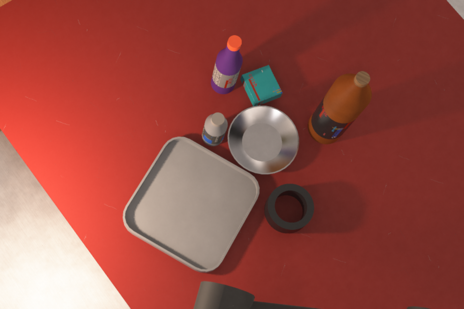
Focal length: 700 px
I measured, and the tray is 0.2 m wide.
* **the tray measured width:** 0.2 m
